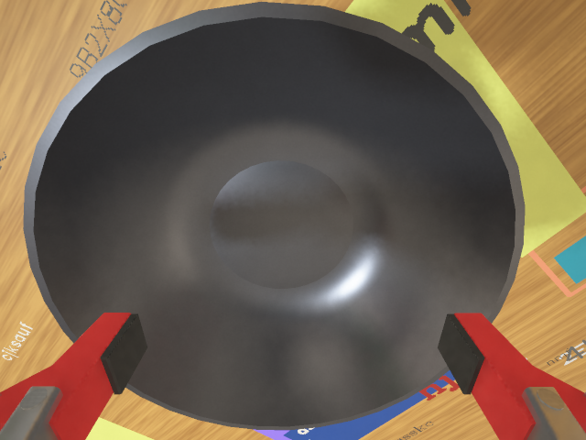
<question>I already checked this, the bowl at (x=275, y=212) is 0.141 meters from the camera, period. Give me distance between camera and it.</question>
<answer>Relative to the camera, the bowl at (x=275, y=212) sits at a depth of 0.141 meters.</answer>
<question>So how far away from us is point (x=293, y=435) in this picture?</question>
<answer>Point (x=293, y=435) sits 0.228 meters from the camera.</answer>
